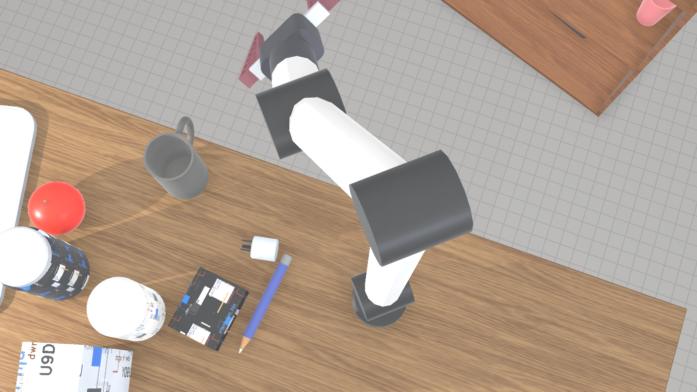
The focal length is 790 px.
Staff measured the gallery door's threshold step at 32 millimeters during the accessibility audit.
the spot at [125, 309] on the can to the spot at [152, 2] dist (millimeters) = 1295
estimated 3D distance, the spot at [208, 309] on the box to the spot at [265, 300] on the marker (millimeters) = 76
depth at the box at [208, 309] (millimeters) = 1043
